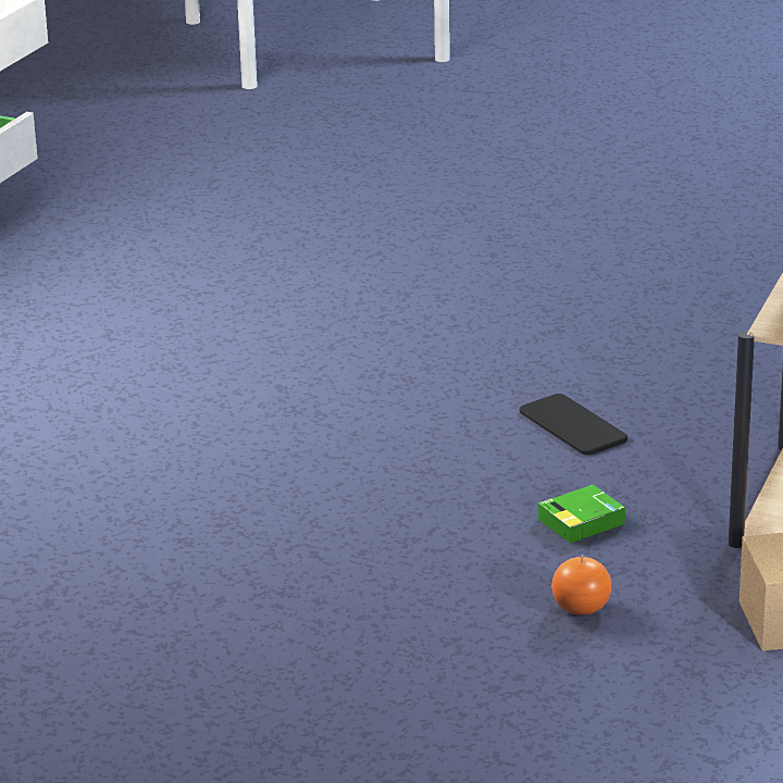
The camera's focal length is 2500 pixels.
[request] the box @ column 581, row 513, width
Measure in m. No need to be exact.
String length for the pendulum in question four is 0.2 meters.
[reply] 0.1
